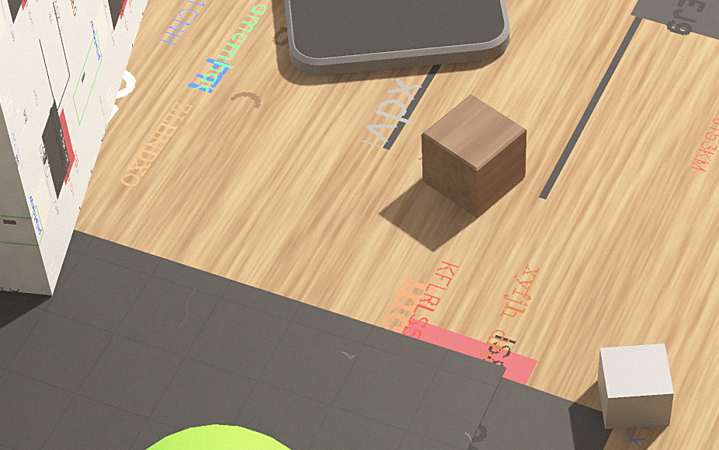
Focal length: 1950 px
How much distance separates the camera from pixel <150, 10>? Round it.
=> 27 inches
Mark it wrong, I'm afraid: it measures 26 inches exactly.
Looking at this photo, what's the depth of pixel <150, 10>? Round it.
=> 26 inches
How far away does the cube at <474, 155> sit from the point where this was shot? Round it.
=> 23 inches
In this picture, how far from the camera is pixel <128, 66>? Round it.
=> 25 inches
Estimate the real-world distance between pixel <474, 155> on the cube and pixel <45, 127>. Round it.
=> 5 inches
